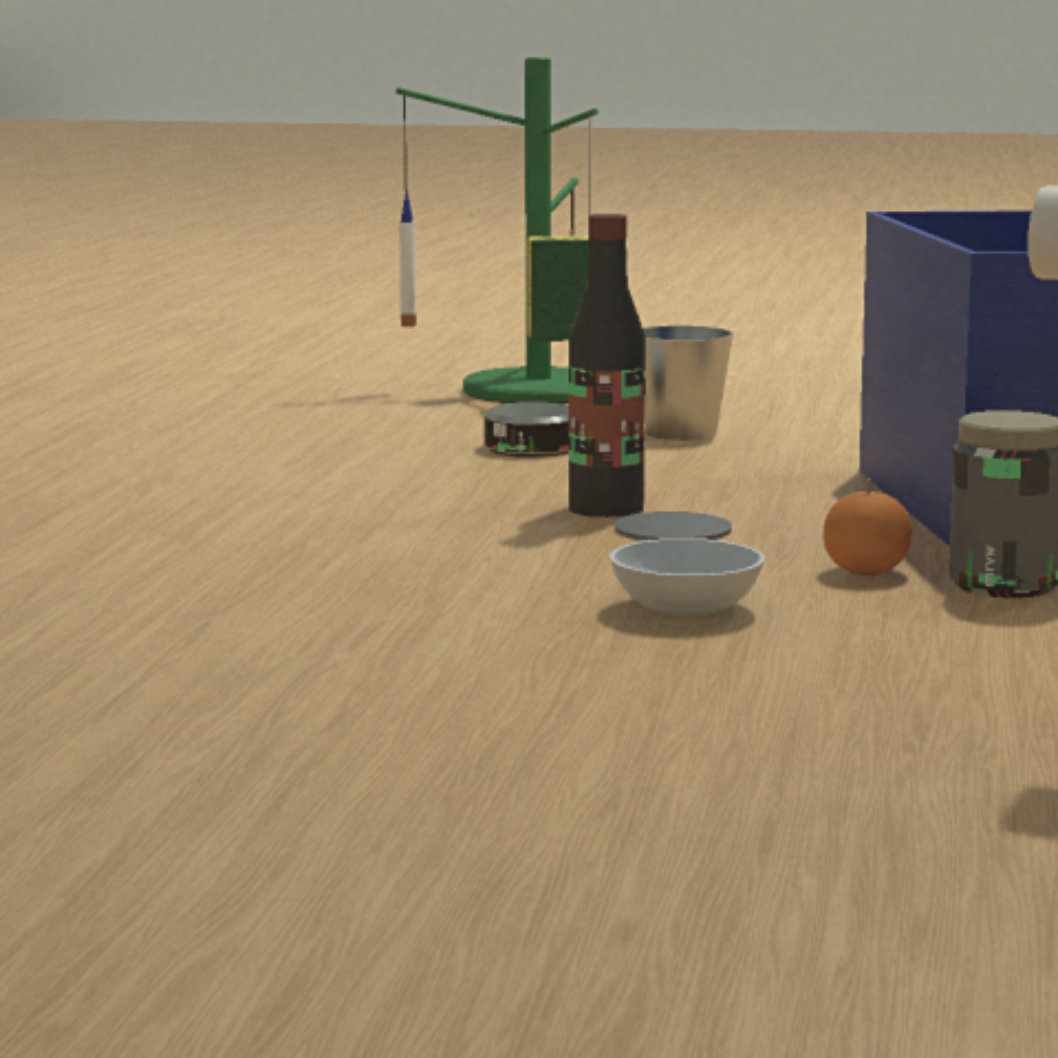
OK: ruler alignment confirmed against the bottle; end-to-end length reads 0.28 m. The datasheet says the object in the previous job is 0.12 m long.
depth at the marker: 2.85 m
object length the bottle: 0.28 m
